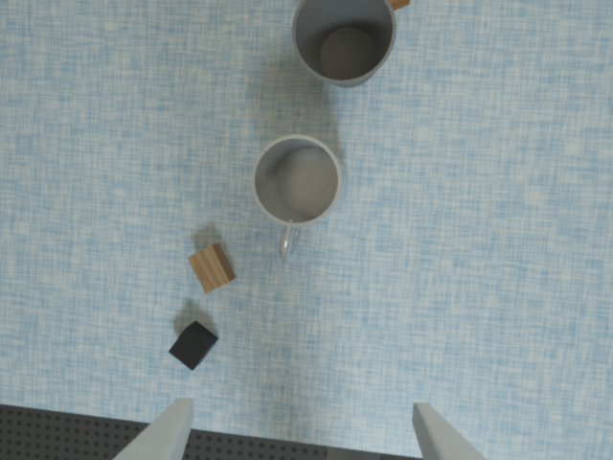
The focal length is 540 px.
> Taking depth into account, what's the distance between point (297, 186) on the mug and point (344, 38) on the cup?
148 millimetres
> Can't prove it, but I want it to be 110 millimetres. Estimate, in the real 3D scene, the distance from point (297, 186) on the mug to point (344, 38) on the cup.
148 millimetres
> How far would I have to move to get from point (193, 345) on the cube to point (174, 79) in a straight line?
267 millimetres
